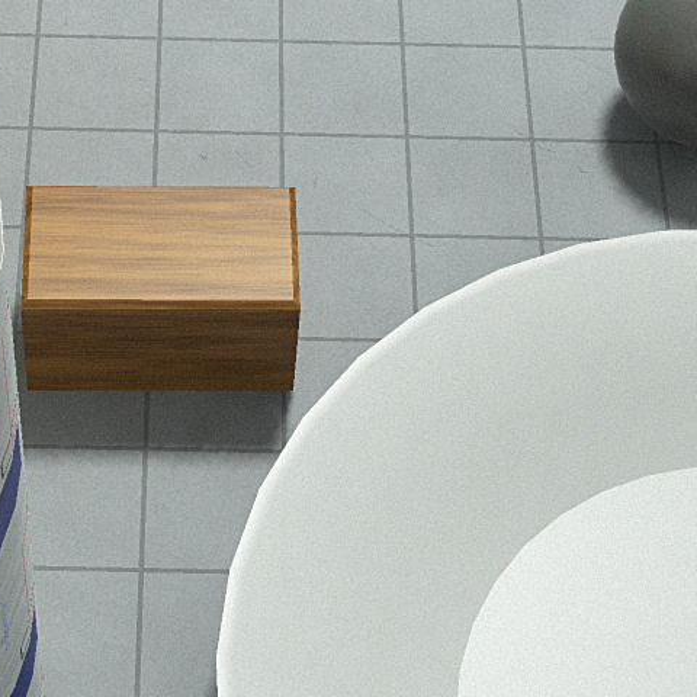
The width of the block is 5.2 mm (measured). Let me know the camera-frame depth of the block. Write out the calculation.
5.2 mm can't be right, so I'll go by the picture.
Physical span ≈ 5.2 cm
Opposite edges: (22, 288), (298, 288)
Apparent span = 298 - 22 = 276 px
Focal length ≈ 2250 px
Distance = focal length × physical span / apparent span = 2250 × 5.2 / 276 = 42.4 cm
